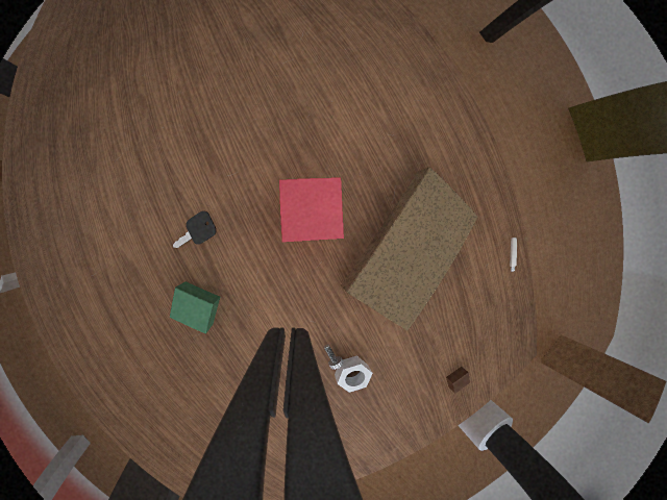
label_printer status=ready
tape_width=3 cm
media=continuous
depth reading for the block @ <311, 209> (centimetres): 16
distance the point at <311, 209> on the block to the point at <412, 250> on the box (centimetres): 10
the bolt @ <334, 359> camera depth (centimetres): 21
